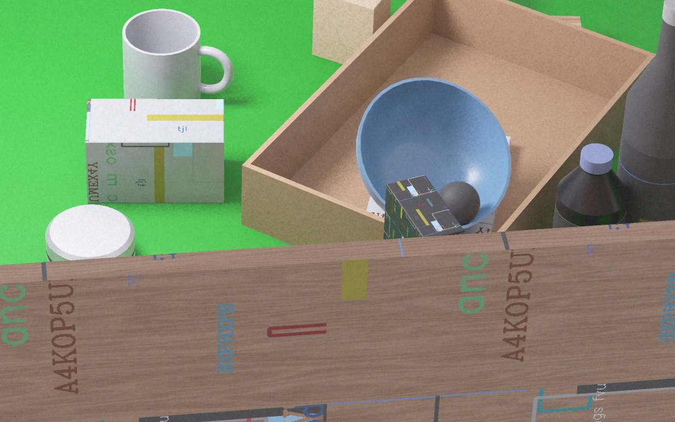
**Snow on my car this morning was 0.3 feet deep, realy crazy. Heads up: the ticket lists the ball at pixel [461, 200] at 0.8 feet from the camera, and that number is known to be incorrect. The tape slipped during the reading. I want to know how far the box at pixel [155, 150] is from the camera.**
8.6 feet

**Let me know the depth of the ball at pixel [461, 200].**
8.5 feet

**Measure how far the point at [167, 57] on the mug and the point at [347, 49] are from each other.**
0.7 feet

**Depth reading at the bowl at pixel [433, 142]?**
8.8 feet

